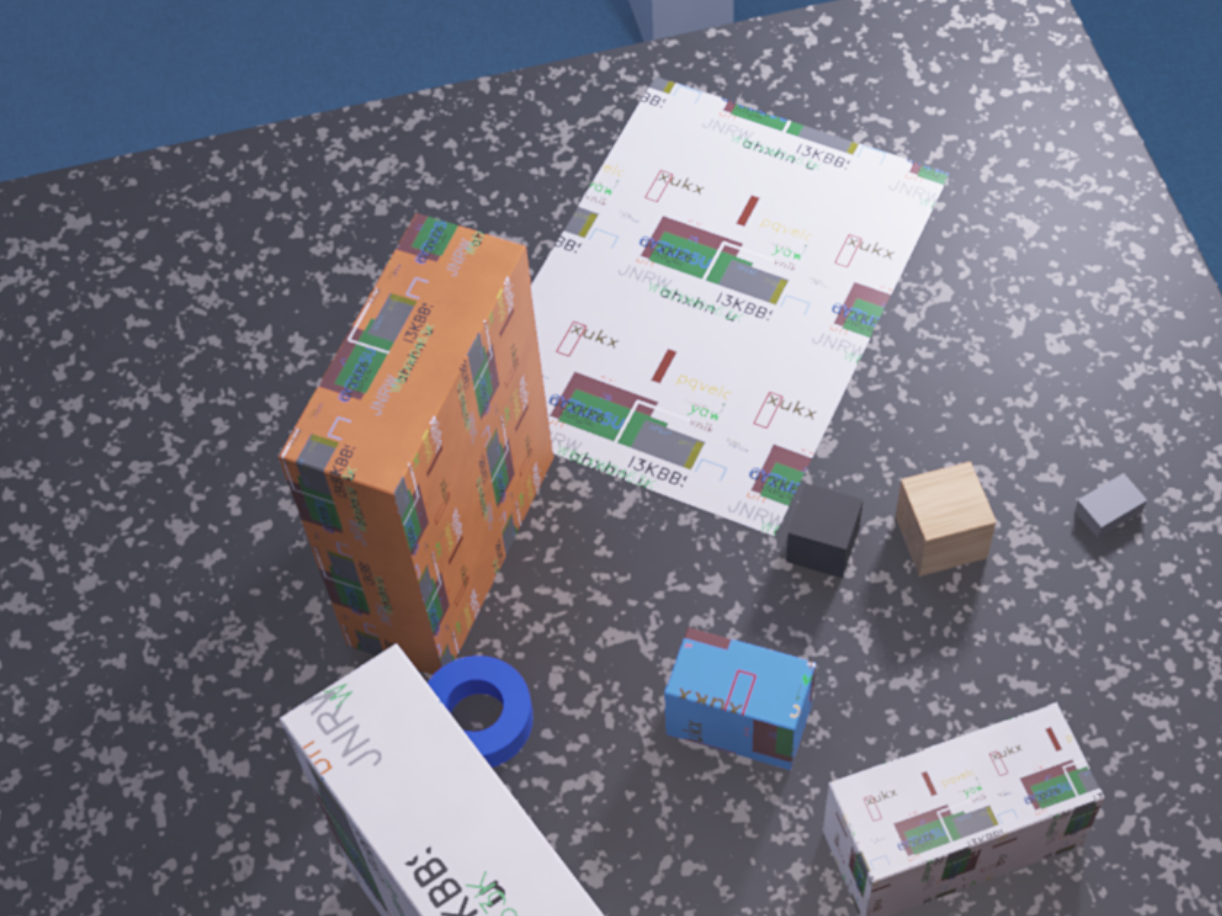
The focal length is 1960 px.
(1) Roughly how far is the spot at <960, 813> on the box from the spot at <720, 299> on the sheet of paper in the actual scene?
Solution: 397 mm
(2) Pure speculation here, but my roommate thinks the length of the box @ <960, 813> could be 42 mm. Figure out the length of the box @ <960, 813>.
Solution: 139 mm
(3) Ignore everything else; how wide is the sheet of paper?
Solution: 209 mm
